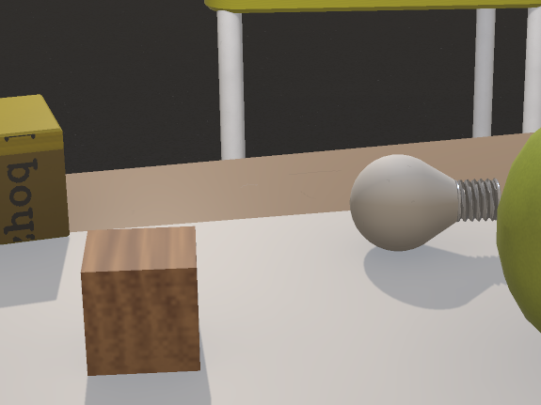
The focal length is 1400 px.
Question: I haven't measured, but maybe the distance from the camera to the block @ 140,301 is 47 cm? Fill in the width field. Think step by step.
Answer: Depth ≈ 36.5 cm
Edge pixels: (83, 303), (196, 298)
Size in pixels = sqrt((196 - 83)^2 + (303 - 298)^2) = 113 px
True size = depth * size in pixels / focal length = 36.5 * 113 / 1400 = 2.9 cm
